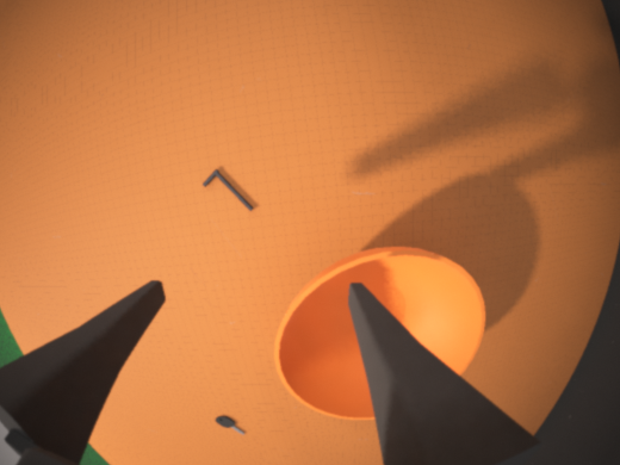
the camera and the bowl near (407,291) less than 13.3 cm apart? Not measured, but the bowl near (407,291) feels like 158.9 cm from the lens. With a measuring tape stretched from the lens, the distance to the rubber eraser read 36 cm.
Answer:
No
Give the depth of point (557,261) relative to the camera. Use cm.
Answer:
21.2 cm
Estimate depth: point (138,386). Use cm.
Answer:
25.8 cm
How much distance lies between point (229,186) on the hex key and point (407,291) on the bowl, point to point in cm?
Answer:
16.1 cm
